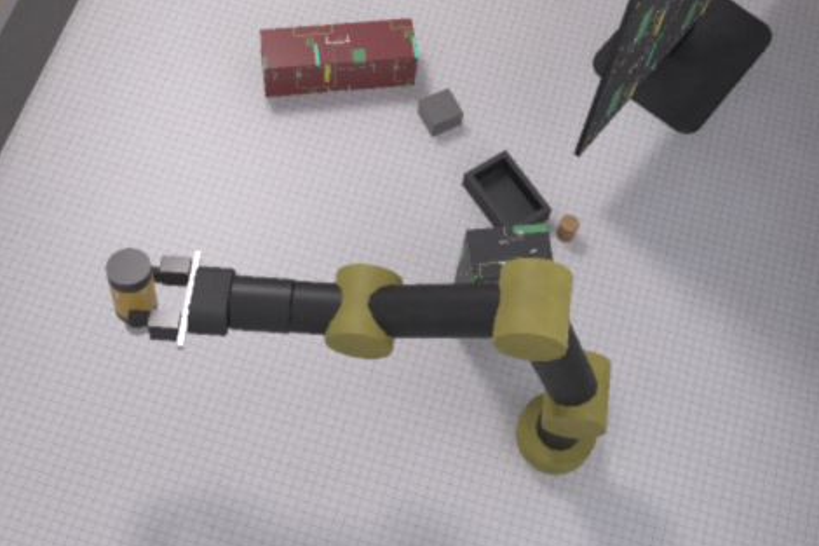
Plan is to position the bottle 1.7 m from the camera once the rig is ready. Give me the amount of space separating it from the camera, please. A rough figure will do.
1.4 m.
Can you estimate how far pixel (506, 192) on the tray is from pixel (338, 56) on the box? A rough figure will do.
0.3 m.
